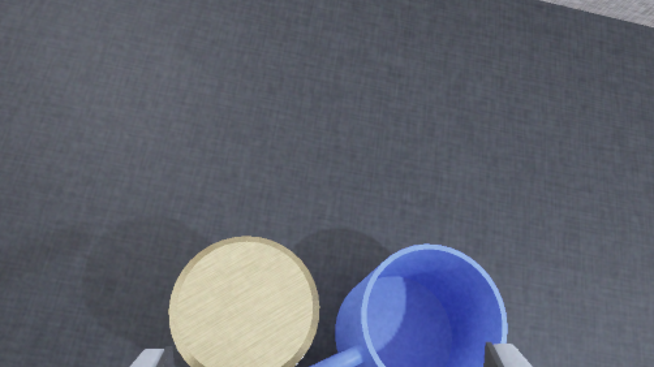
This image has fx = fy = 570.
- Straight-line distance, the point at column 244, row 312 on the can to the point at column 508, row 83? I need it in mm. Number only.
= 324
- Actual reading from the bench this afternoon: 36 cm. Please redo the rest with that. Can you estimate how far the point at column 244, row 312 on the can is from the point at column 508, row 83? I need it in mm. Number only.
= 360
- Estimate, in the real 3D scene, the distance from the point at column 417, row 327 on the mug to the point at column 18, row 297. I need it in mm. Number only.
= 293
